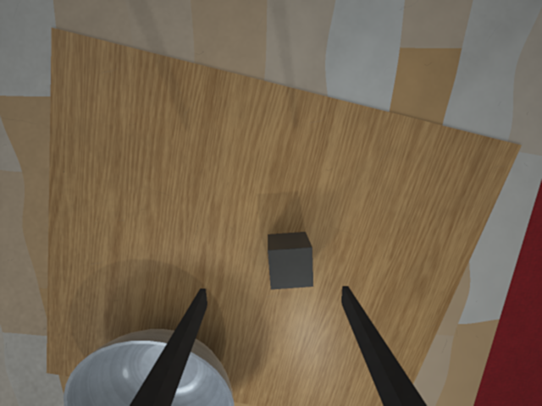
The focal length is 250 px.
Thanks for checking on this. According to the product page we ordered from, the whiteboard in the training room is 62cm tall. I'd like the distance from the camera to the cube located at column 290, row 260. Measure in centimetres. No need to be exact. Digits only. 21
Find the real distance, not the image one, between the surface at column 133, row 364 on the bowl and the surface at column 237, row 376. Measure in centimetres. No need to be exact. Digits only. 12
